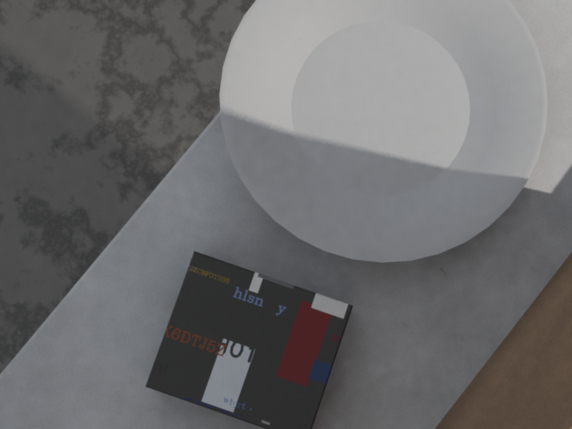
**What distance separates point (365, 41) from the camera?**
Around 22 inches.

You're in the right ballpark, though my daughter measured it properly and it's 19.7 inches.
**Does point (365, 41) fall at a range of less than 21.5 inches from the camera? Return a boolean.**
True

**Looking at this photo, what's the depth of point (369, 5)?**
Depth: 19.7 inches.

